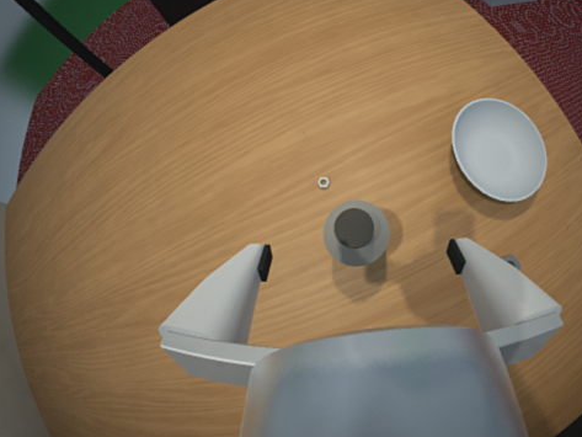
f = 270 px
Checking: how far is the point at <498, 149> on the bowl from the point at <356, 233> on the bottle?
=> 25.8 cm
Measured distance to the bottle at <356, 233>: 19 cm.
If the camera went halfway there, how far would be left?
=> 9.5 cm
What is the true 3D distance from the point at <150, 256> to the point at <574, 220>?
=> 64.9 cm
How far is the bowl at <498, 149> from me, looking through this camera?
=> 26.5 cm
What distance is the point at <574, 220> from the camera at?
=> 21.6 cm
